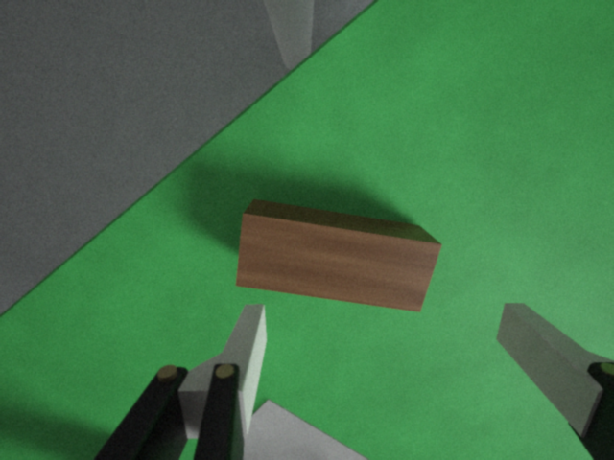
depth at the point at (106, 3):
95.8 centimetres
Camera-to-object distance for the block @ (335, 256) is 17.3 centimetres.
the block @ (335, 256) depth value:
17.3 centimetres
